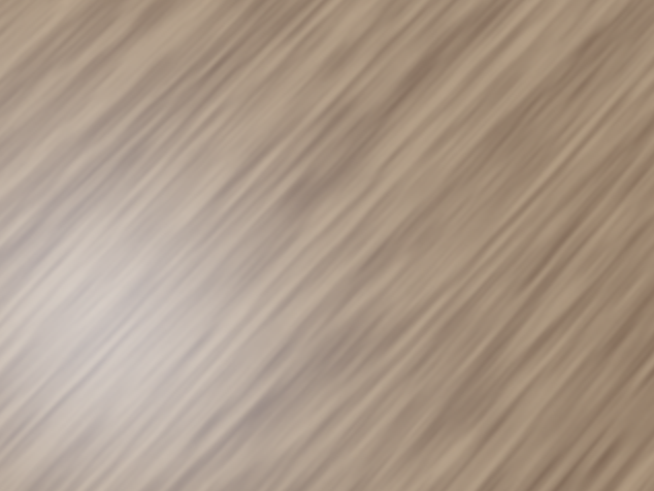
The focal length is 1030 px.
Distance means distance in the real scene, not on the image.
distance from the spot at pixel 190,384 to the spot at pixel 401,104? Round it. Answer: 13 cm
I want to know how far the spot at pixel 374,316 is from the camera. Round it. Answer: 36 cm
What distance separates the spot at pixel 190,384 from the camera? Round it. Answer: 36 cm
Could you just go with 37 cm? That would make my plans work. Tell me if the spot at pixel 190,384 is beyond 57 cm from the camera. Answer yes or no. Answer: No
